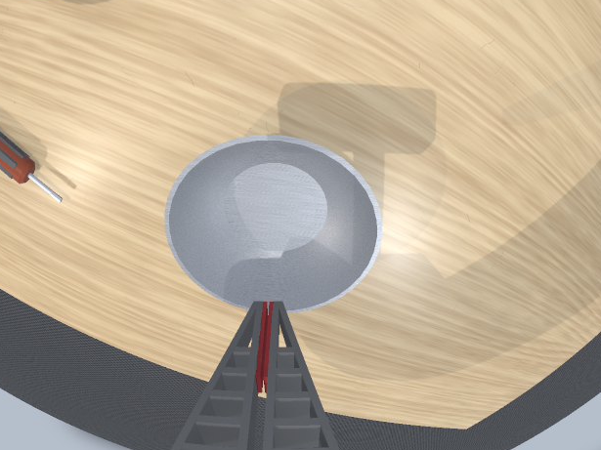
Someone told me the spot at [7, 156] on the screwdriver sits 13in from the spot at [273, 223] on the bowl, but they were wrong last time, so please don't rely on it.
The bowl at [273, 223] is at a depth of 9in.
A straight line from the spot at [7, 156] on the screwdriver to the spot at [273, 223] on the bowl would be 8in long.
